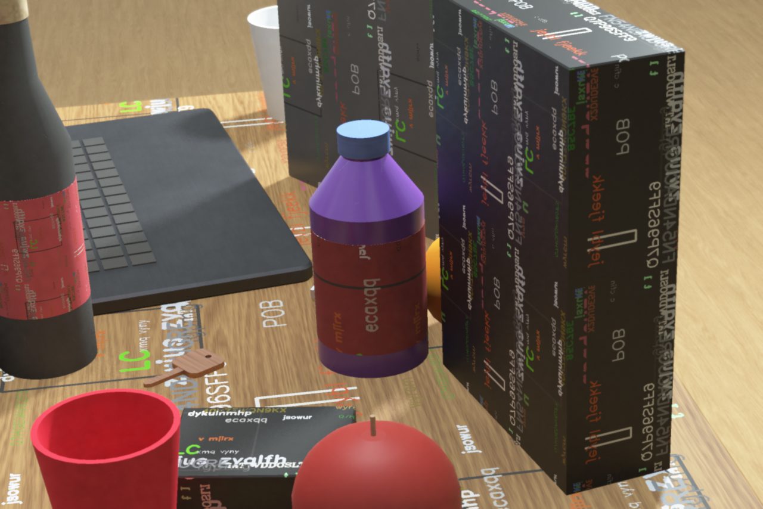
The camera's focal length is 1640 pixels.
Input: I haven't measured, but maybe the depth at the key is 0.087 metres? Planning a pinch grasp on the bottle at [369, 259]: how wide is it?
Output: approx. 0.066 metres
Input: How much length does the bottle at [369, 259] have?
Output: approx. 0.15 metres
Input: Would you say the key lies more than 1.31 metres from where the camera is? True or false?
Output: false
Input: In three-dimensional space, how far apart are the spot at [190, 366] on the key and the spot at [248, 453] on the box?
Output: approx. 0.154 metres
